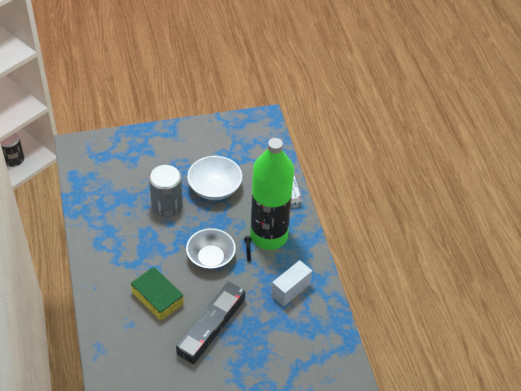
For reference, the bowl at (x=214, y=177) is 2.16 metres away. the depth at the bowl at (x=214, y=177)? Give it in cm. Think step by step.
Depth ≈ 216.0 cm (your figure)
Answer: 216.0 cm
